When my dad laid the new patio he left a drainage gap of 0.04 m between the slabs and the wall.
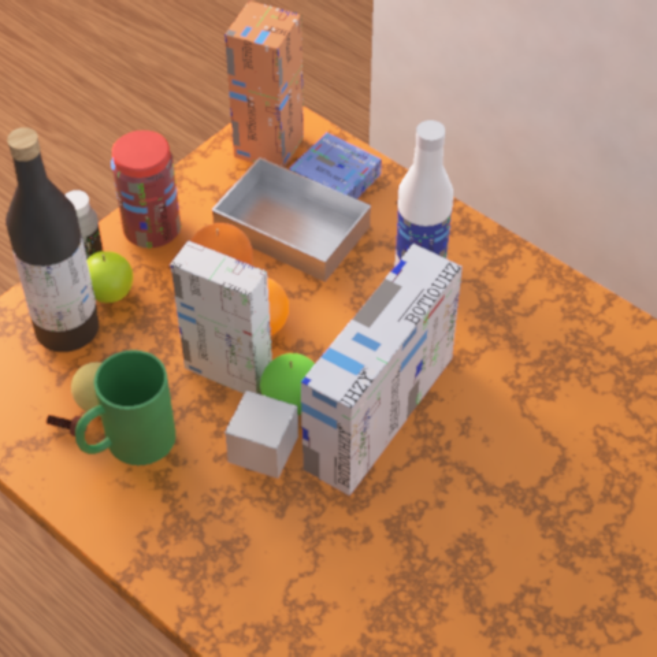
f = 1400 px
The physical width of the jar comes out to 0.07 m.
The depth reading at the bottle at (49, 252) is 1.47 m.
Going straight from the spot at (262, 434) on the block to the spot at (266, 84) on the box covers 0.46 m.
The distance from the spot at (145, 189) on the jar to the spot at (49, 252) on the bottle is 0.19 m.
